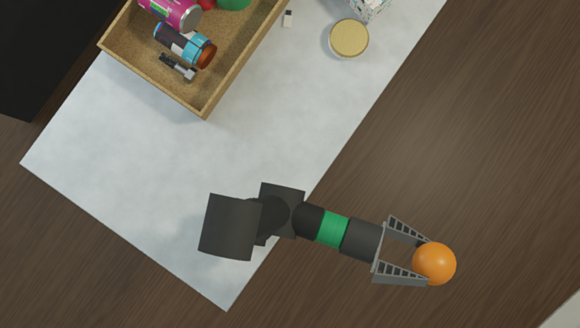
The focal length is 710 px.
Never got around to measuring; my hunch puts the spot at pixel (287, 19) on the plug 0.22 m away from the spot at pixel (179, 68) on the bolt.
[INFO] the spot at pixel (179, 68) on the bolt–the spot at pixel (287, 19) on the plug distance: 0.25 m.
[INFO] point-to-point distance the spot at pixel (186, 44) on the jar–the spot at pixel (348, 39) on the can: 0.34 m.
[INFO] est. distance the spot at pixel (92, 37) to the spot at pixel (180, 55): 0.98 m.
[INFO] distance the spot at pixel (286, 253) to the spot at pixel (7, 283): 0.91 m.
